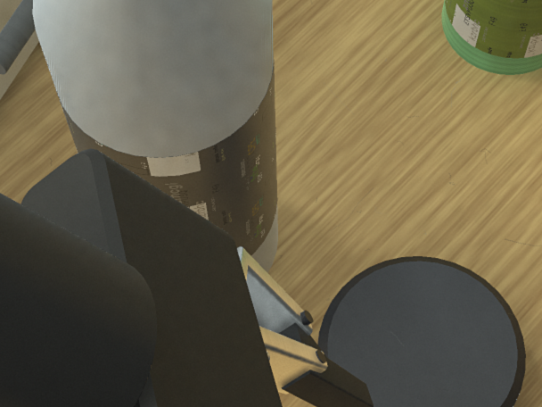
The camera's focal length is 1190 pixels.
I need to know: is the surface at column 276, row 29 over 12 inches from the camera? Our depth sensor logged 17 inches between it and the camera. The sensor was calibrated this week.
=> Yep.
